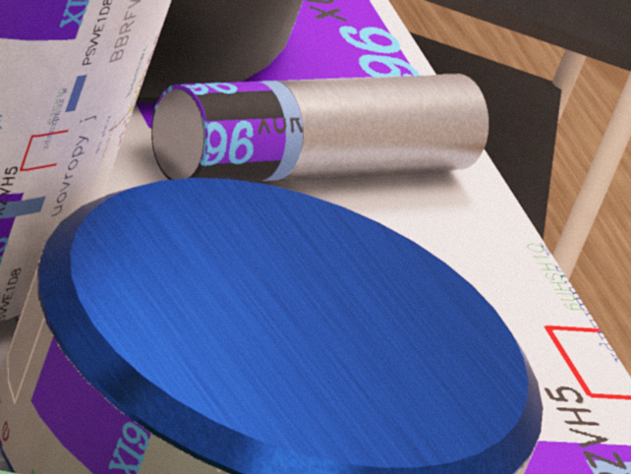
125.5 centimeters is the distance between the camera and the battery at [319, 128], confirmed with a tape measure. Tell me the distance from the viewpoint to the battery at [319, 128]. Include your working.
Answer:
Depth = 125.5 cm (as stated)
Answer: 125.5 cm
